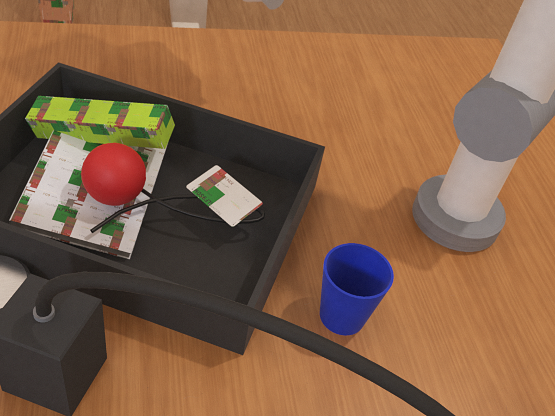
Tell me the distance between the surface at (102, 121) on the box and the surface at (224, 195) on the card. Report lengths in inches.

approx. 7 inches

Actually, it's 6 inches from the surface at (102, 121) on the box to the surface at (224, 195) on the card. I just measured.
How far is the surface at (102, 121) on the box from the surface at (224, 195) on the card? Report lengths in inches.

6 inches

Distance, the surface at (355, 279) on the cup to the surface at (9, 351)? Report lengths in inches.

approx. 13 inches

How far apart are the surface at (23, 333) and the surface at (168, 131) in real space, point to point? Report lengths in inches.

approx. 11 inches

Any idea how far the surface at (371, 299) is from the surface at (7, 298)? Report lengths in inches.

approx. 13 inches

